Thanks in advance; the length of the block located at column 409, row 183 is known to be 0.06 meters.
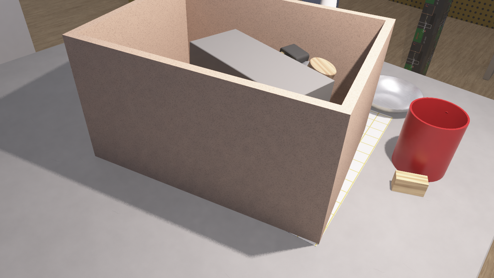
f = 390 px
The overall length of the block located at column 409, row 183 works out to 0.06 meters.
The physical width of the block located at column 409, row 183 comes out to 0.04 meters.
